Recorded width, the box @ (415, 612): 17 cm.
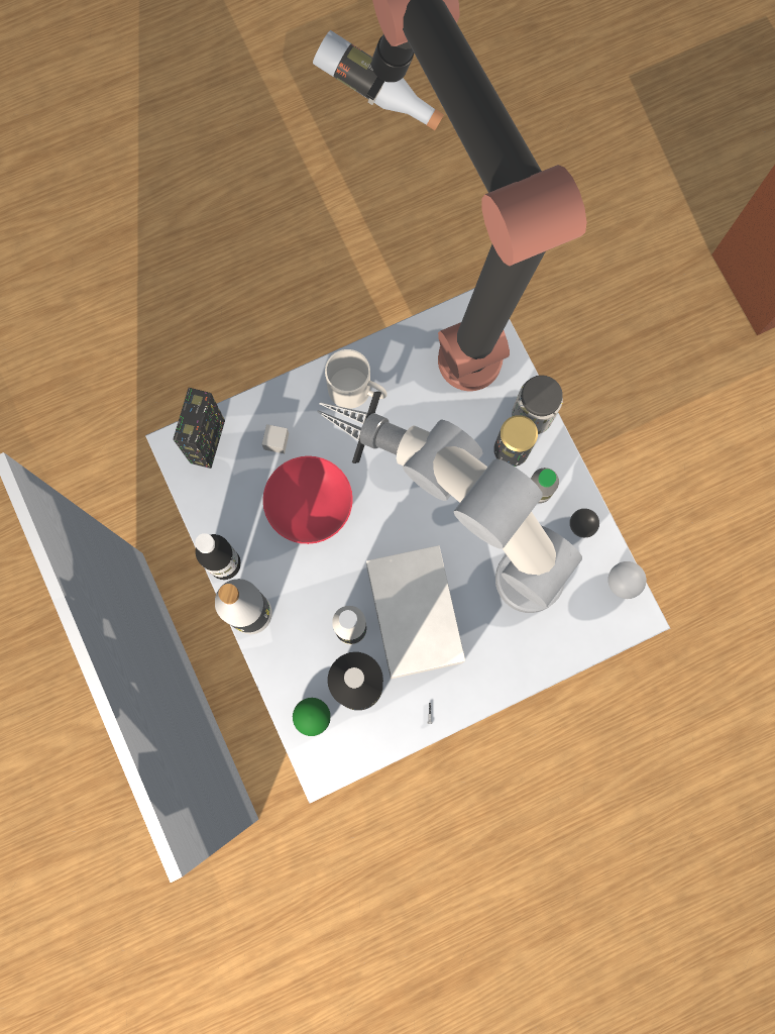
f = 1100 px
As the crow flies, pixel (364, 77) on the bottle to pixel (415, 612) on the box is 117 cm.
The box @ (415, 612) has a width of 17 cm.
